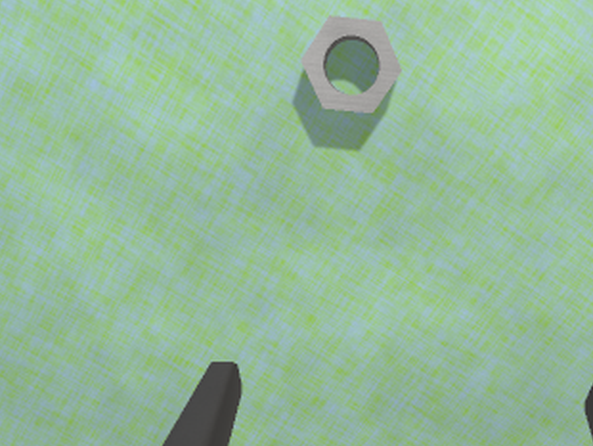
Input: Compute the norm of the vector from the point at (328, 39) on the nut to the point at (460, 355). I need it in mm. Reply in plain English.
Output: About 146 mm.
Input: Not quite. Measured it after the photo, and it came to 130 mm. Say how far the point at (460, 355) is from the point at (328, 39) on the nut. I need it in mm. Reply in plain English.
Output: It comes to 130 mm.
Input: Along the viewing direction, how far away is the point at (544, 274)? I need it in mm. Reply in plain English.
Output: 202 mm.
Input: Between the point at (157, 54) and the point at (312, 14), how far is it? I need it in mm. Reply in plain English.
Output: Straight line: 55 mm.
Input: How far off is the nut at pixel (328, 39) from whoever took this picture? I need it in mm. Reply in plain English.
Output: Depth: 178 mm.
